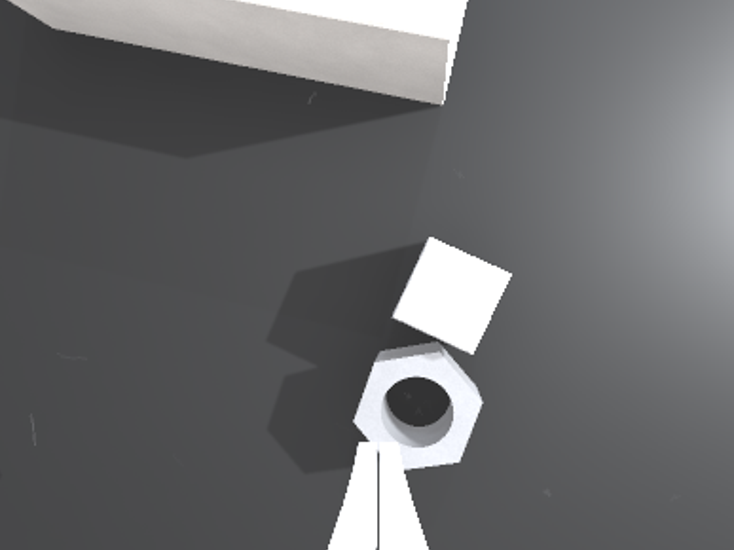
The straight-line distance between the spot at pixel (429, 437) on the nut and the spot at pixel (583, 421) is 5.8 cm.
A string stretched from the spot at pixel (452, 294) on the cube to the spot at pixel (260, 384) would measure 8.7 cm.
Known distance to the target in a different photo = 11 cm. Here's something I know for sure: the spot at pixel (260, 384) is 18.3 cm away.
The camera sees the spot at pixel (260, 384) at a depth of 18.3 cm.
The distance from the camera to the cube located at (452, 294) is 14.5 cm.
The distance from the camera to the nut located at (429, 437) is 16.2 cm.
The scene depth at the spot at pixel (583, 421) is 16.7 cm.
